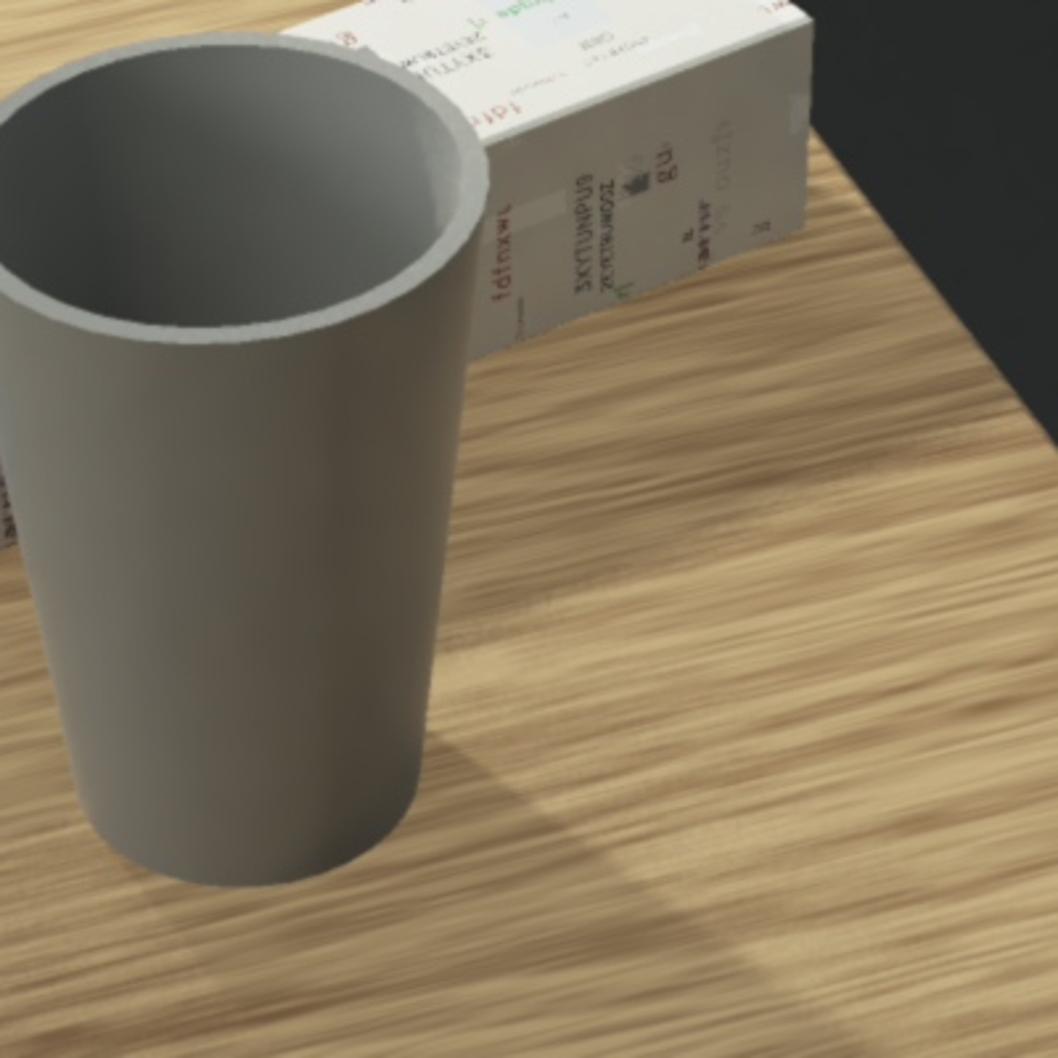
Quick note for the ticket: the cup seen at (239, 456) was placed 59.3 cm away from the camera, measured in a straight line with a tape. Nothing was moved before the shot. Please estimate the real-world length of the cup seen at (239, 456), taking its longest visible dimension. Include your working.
Depth ≈ 59.3 cm (your figure)
Edges: (181, 34), (365, 849)
Span in the image = √((365 - 181)² + (849 - 34)²) = 836 px
Focal length ≈ 4690 px
Actual span = depth · span in the image / focal length = 59.3 · 836 / 4690 = 10.6 cm
